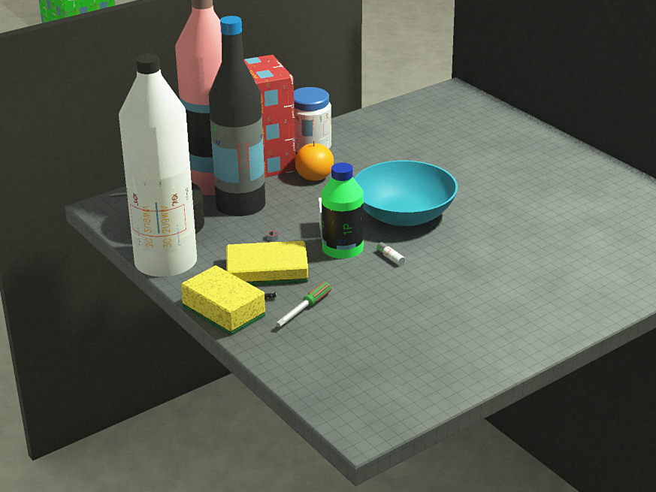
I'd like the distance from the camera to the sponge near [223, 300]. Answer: 1.64 m
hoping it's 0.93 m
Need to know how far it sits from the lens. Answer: 1.64 m
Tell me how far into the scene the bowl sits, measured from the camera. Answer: 1.95 m
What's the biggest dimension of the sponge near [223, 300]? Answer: 0.11 m
